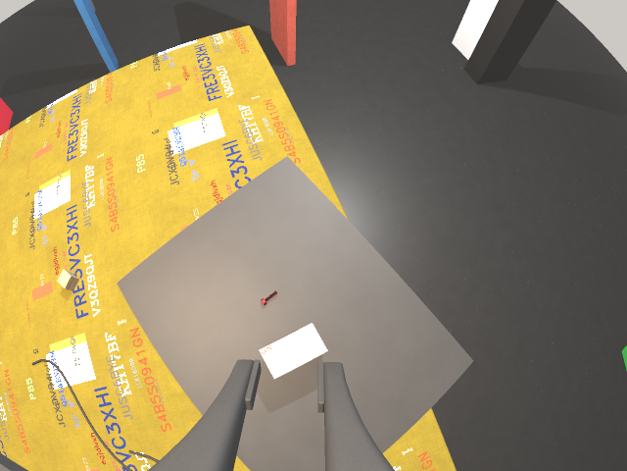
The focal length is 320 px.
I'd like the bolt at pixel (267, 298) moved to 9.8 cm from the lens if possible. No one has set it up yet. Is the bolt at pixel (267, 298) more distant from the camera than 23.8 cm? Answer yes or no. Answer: Yes
